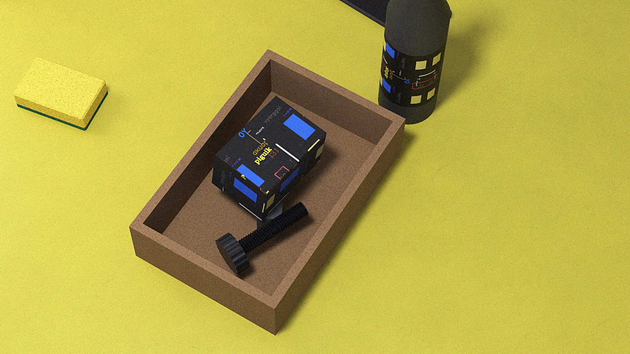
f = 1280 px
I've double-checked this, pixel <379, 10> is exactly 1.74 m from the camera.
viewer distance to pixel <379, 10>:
1.74 m
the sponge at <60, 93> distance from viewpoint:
1.64 m
